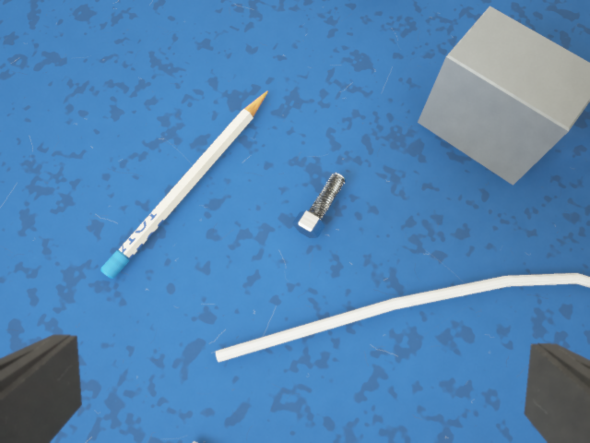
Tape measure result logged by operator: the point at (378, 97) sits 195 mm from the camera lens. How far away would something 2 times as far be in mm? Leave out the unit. 390
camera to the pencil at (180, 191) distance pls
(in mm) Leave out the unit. 175
